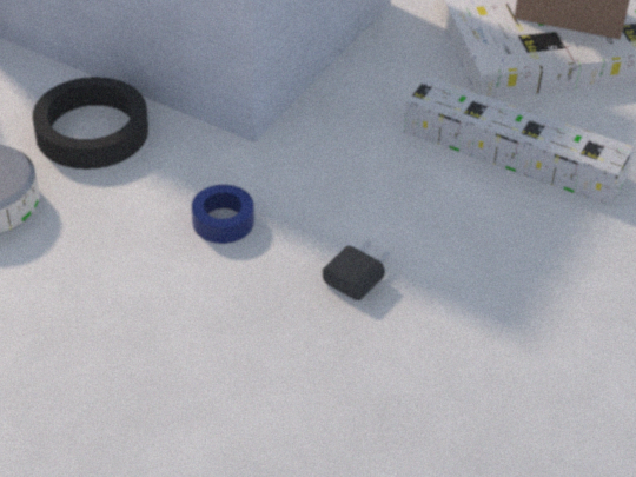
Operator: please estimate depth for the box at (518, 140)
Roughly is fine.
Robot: 43 in
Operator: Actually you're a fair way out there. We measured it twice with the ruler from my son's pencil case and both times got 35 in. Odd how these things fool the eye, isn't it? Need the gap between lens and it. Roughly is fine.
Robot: 35 in
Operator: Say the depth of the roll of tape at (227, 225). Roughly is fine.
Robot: 33 in
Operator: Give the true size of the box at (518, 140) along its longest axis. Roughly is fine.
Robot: 7 in
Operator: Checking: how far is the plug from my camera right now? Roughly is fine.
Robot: 32 in
